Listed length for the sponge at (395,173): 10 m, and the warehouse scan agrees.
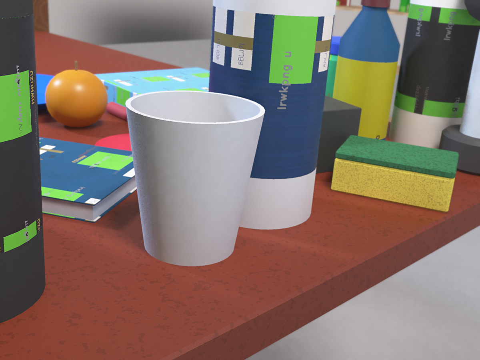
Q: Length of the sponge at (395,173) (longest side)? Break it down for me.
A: 10 m can't be right, so I'll go by the picture.
Distance from the camera ≈ 51.3 cm
Edges: (334, 163), (453, 182)
Span in the image = √((453 − 334)² + (182 − 163)²) = 121 px
Focal length ≈ 610 px
Physical span = distance from the camera × span in the image ÷ focal length = 51.3 × 121 ÷ 610 = 10.2 cm
